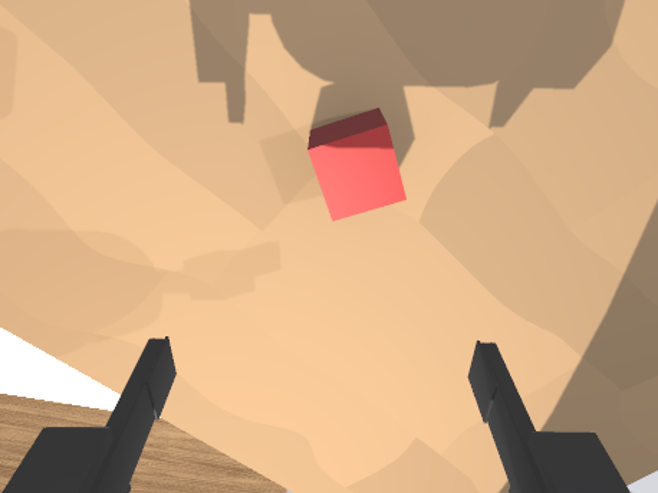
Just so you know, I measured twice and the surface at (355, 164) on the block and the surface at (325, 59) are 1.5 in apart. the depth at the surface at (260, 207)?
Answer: 6.8 in
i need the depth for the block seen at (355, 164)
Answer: 5.5 in
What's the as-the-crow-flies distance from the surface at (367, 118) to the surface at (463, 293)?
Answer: 3.5 in
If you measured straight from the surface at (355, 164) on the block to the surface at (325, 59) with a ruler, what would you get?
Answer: 1.5 in
